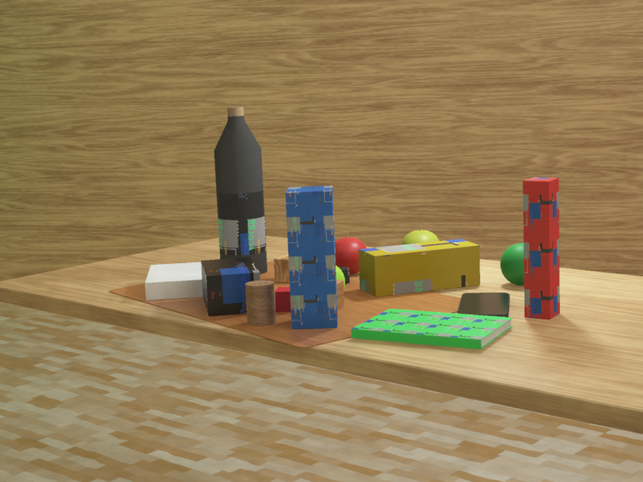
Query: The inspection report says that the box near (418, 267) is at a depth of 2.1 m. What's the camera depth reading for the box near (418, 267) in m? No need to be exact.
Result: 2.1
